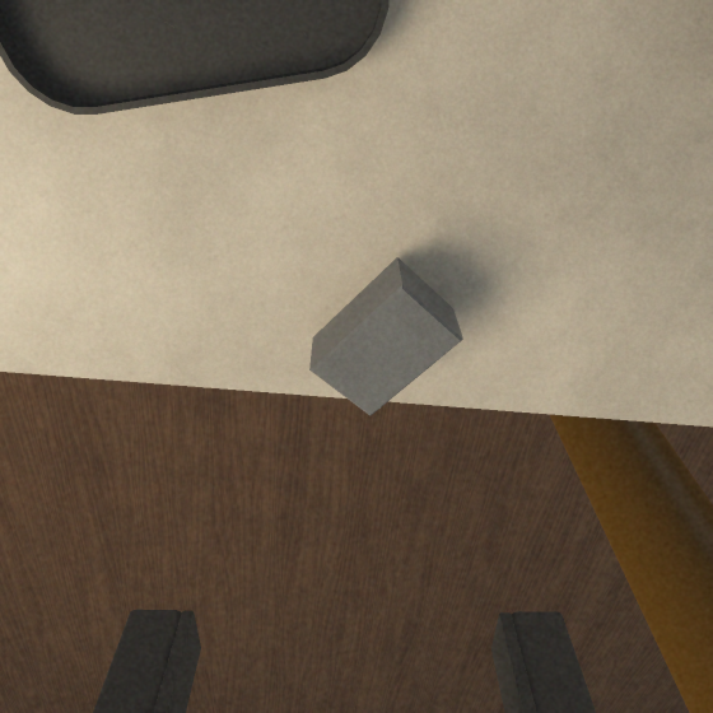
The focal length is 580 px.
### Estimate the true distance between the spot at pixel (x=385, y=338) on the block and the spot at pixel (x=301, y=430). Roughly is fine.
About 1.01 m.

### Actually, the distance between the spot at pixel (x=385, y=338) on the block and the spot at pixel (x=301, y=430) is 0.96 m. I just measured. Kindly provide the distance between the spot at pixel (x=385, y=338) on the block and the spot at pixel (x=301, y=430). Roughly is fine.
0.96 m.

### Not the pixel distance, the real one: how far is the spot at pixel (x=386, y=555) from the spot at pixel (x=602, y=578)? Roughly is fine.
About 0.53 m.

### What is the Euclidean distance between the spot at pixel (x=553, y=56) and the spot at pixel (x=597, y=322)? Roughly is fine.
About 0.09 m.

